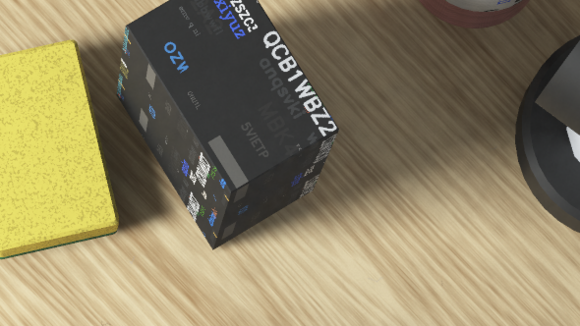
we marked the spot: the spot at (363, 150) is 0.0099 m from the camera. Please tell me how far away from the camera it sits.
Roughly 2.01 m. The 0.0099 m figure must have the wrong number or unit.
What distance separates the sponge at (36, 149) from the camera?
around 1.96 m
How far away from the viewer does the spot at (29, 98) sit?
around 1.96 m
